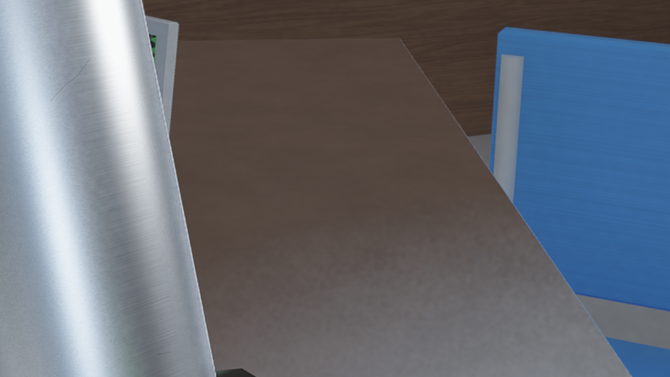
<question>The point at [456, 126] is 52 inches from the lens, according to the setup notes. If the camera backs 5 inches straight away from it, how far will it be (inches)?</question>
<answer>57 inches</answer>
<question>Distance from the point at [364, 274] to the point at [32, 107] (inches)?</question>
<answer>~24.8 inches</answer>
